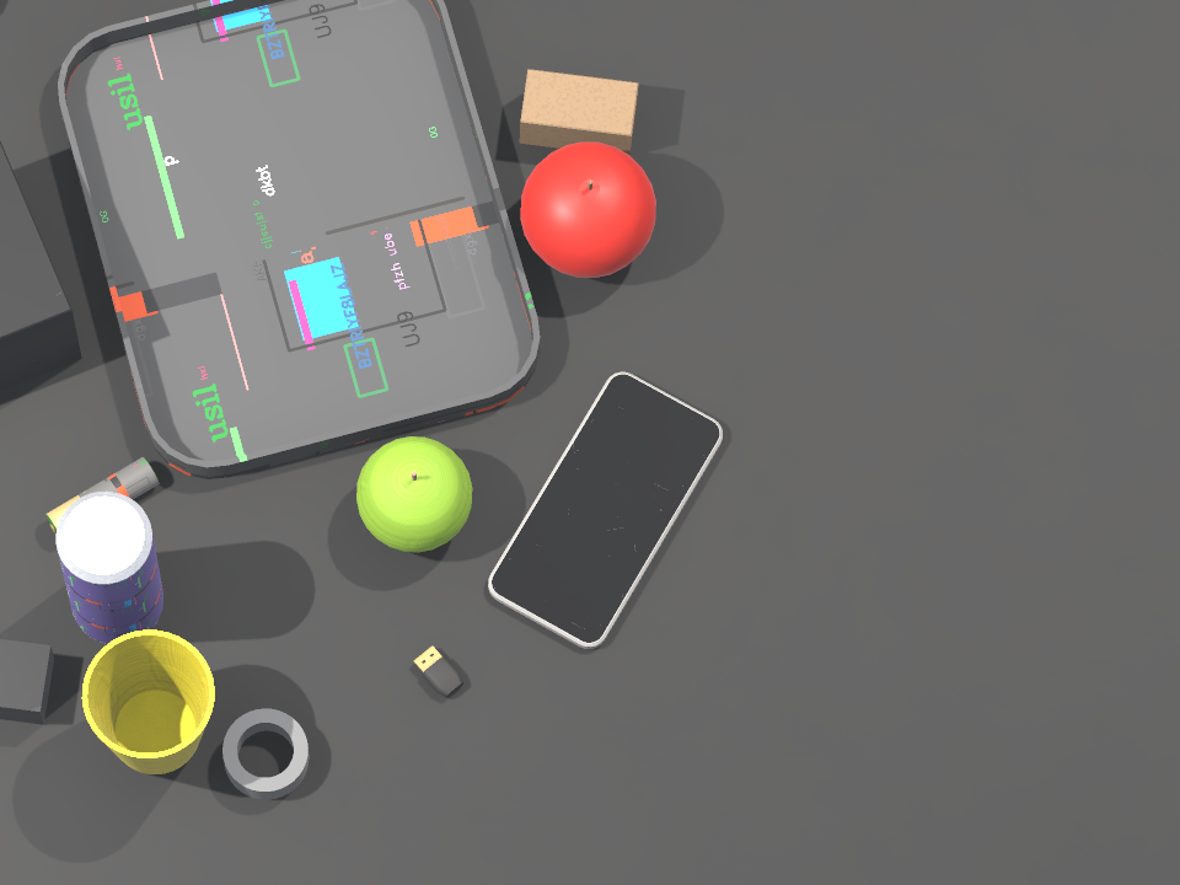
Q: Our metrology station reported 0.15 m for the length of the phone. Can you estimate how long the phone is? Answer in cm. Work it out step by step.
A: Physical span = 15.0 cm (your figure)
There's nothing to calculate: the length is 15.0 cm.
